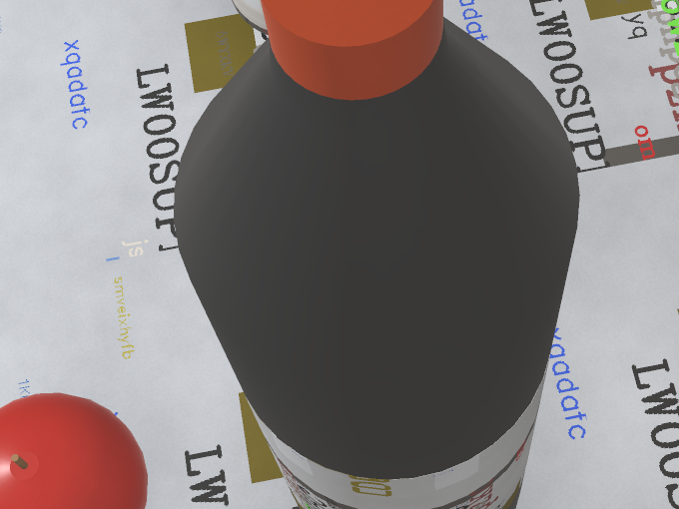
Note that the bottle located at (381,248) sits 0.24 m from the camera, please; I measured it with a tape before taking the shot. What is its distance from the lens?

0.24 m

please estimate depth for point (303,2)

0.205 m

